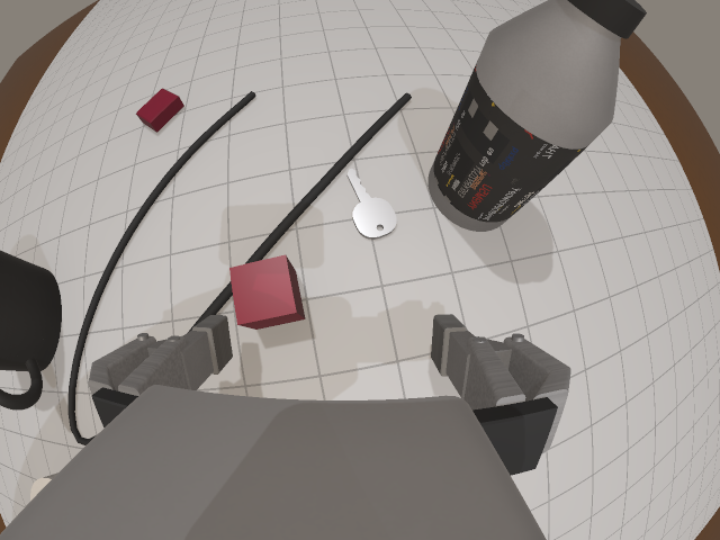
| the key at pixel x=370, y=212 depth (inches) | 6.8 |
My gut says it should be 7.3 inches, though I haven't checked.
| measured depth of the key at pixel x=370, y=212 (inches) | 6.8 |
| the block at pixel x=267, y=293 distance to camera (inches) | 5.2 |
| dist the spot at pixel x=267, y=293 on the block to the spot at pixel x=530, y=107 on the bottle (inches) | 5.1 |
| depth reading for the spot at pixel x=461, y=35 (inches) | 9.3 |
